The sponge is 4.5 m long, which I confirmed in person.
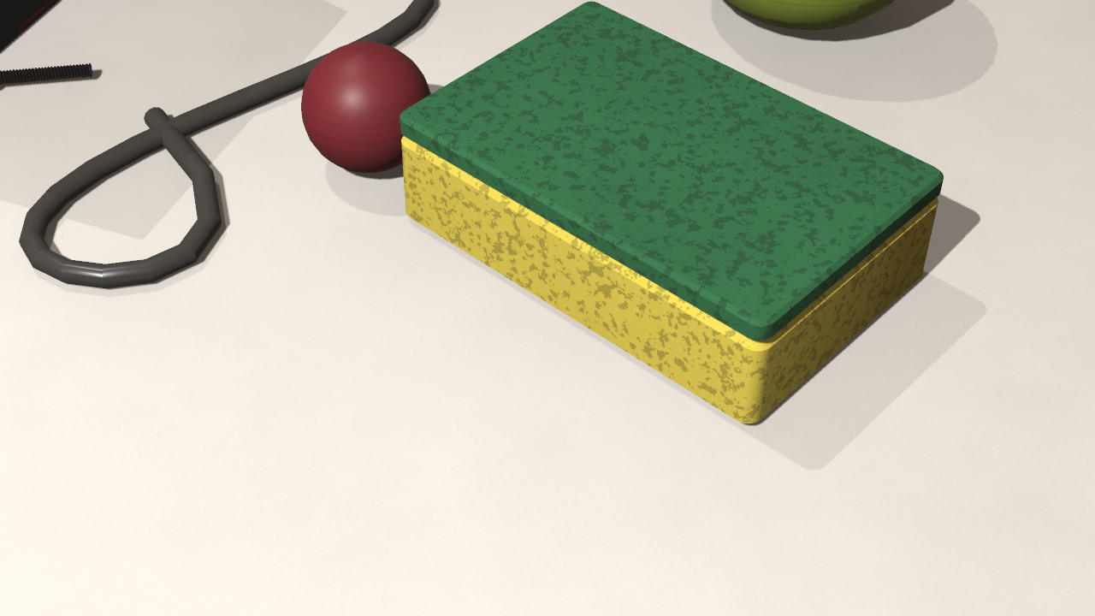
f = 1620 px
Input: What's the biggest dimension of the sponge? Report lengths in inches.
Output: Roughly 4.5 inches. The 4.5 m figure must have the wrong number or unit.
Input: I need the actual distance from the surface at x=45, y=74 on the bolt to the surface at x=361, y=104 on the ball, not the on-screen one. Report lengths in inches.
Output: 4.1 inches
